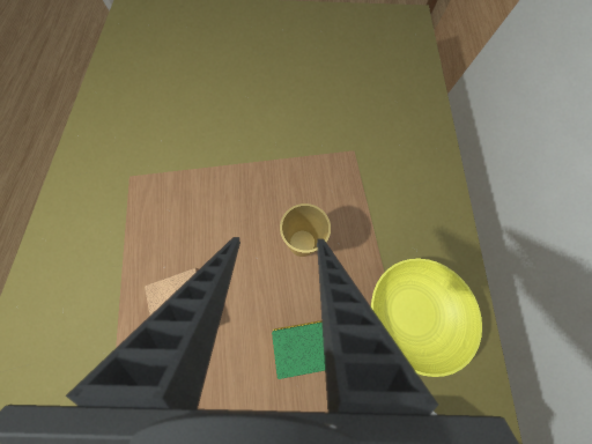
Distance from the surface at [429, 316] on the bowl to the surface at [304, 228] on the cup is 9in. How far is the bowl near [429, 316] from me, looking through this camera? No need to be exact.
roughly 14in

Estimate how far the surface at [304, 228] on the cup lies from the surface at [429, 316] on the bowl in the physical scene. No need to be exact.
9in

